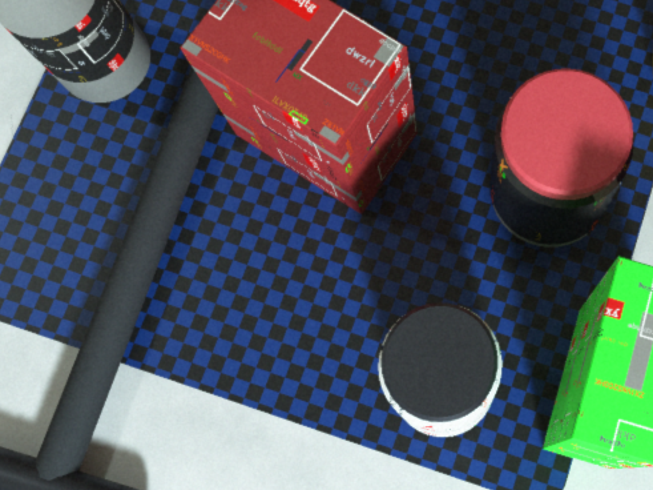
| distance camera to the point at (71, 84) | 74 cm |
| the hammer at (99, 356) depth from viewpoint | 71 cm |
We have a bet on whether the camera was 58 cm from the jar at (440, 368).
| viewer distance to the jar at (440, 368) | 57 cm |
